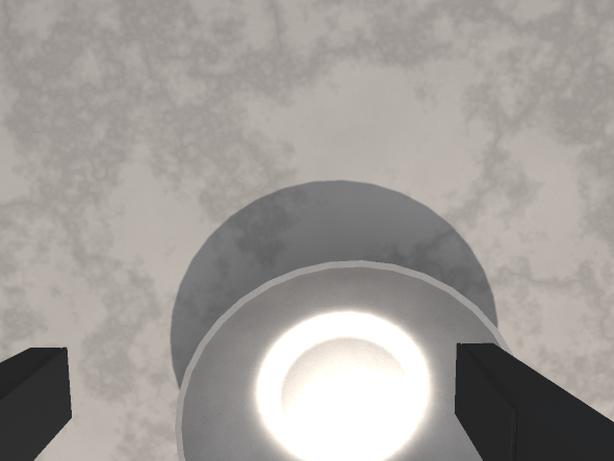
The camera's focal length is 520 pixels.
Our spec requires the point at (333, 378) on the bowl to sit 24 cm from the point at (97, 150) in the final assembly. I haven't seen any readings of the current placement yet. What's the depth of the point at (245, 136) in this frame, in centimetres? 25.7cm
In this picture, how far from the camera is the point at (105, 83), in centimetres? 25.2cm
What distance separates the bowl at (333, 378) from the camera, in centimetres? 27.4cm
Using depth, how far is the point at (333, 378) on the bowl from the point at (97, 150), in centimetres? 16.7cm
